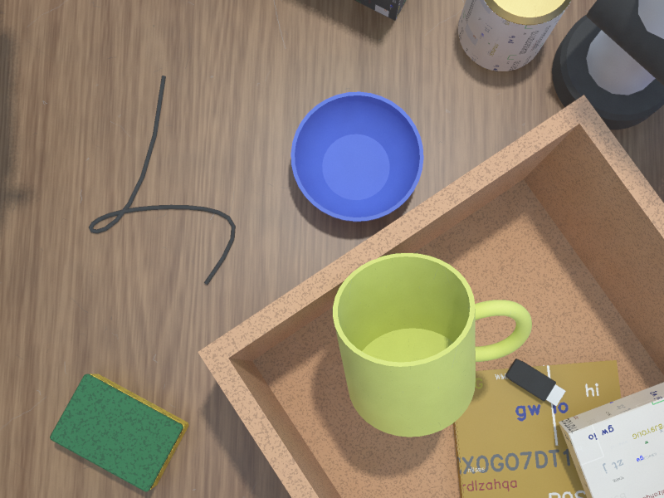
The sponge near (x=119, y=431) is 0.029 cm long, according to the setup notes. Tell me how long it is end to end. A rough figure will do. About 9 cm, going by the photo. Is 0.029 cm a typo?
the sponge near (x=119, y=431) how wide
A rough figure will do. approximately 6 cm
